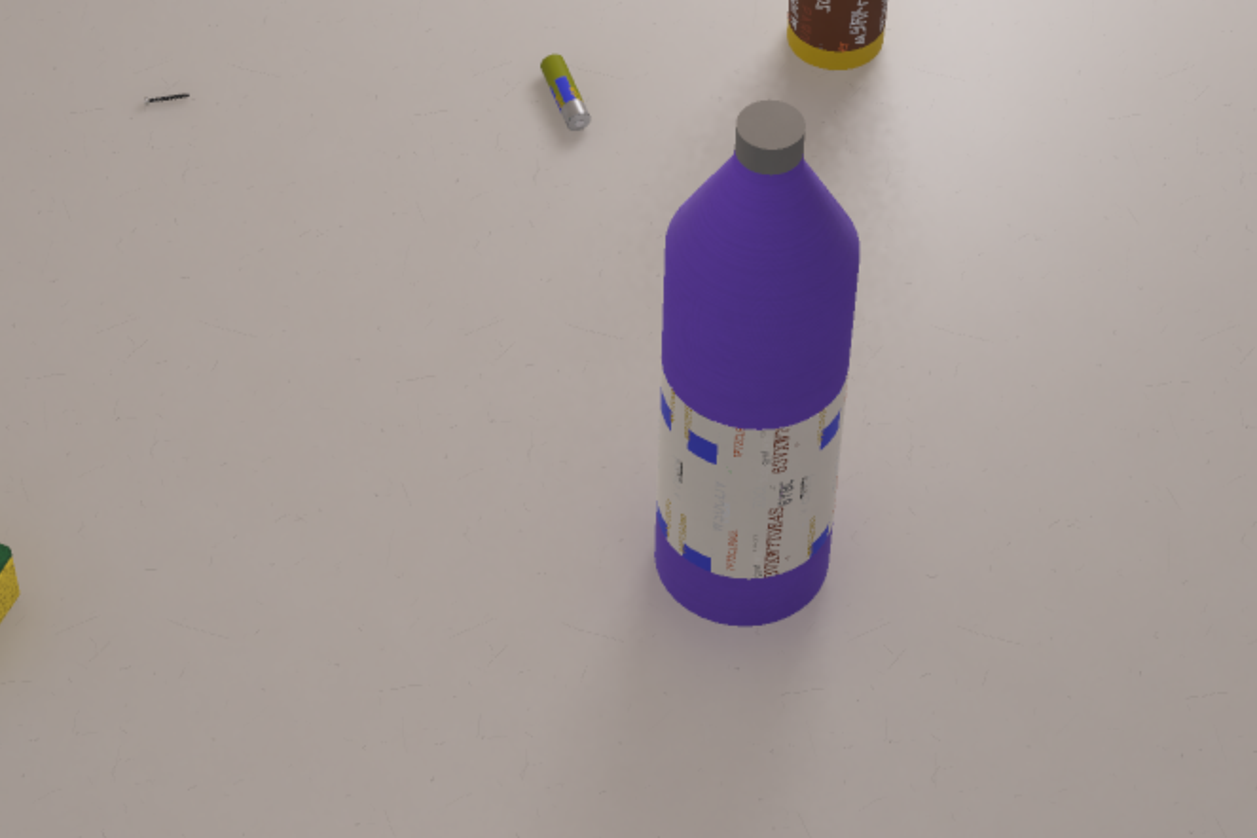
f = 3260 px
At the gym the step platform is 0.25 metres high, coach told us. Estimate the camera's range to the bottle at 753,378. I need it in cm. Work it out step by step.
Actual span ≈ 8.6 cm
Opposite edges: (662, 357), (849, 369)
Apparent span = √((849 - 662)² + (369 - 357)²) = 187 px
Distance = focal length × actual span / apparent span = 3260 × 8.6 / 187 = 149.9 cm
